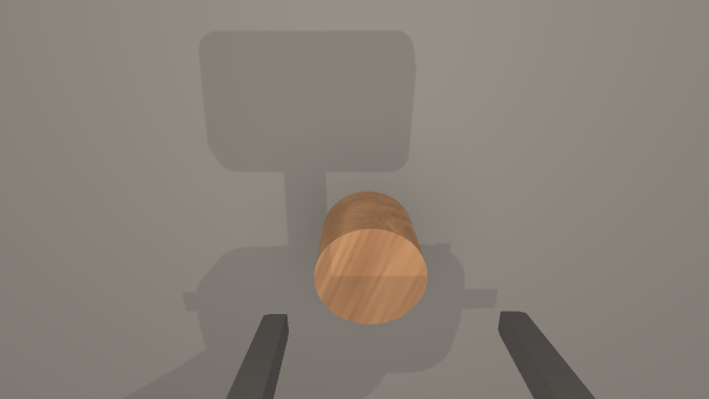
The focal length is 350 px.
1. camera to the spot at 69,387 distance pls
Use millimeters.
~196 mm.
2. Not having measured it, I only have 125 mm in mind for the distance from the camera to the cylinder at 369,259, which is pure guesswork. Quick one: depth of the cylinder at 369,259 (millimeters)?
~123 mm.
